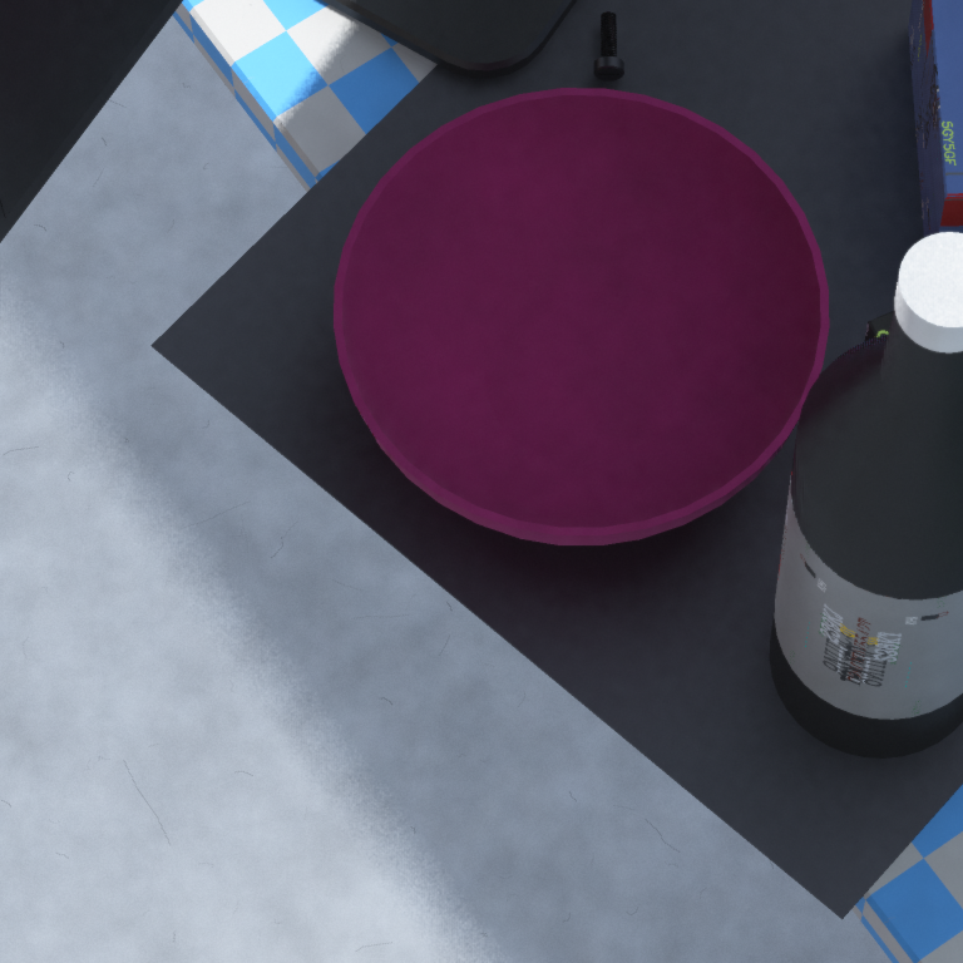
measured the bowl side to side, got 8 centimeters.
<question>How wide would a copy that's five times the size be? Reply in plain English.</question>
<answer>Going by the figure you gave, it's 40 centimeters.</answer>
